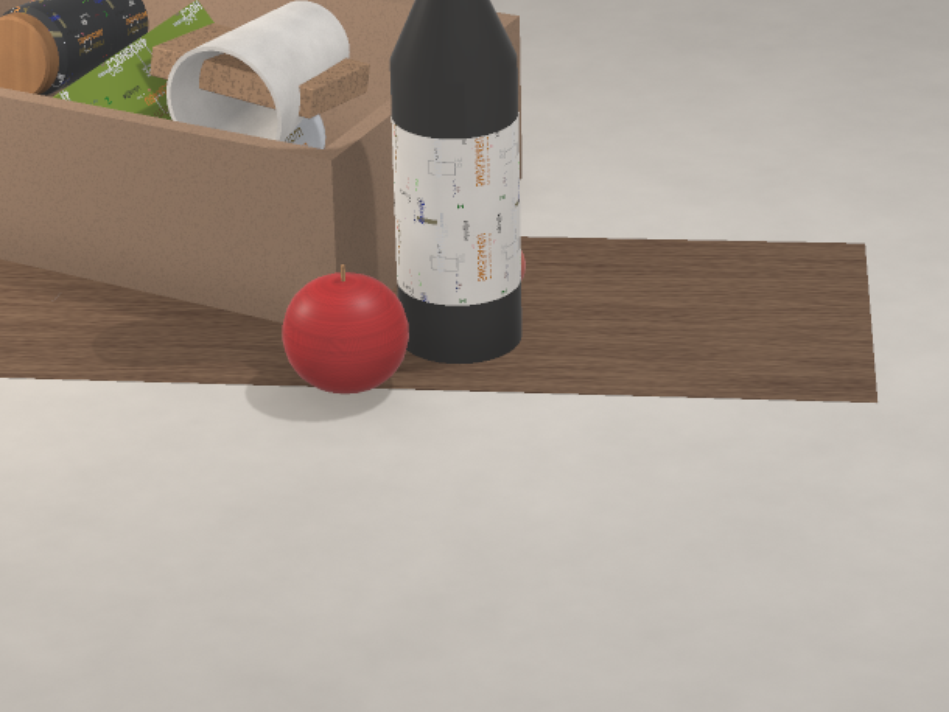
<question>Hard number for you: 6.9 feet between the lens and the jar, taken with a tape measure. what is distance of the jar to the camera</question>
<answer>6.9 feet</answer>
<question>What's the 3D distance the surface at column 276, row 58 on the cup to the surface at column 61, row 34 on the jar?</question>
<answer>0.6 feet</answer>
